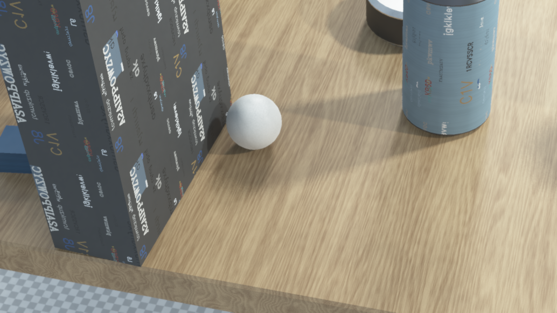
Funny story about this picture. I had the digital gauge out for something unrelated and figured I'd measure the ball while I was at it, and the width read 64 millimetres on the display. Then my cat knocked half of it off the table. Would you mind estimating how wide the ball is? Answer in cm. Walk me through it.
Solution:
Real size = 6.4 cm (as stated)
There's nothing to calculate: the width is 6.4 cm.
